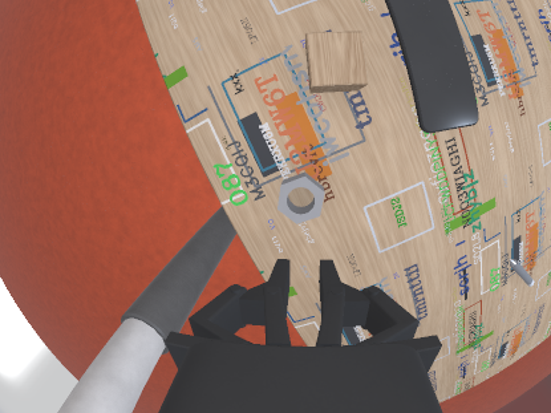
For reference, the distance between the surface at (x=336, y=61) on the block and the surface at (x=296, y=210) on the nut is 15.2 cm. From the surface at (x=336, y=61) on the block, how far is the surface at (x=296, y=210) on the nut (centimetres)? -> 15.2 centimeters
